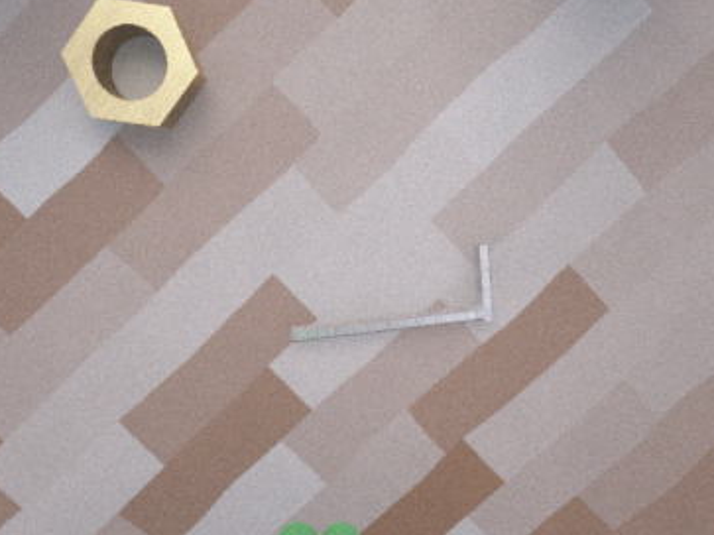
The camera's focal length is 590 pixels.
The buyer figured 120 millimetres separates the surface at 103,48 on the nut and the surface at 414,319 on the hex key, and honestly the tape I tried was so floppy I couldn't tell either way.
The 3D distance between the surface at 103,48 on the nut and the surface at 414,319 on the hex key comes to 148 millimetres.
